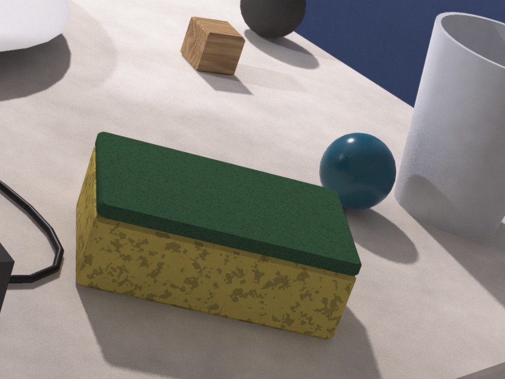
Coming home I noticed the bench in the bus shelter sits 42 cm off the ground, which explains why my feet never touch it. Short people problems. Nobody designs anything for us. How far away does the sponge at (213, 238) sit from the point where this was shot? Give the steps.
Actual size: about 12.7 cm
Opposite edges: (76, 204), (356, 274)
Size in pixels = sqrt((356 - 76)^2 + (274 - 204)^2) = 289 px
Focal length: about 1500 px
Depth = focal length * actual size / size in pixels = 1500 * 12.7 / 289 = 65.9 cm
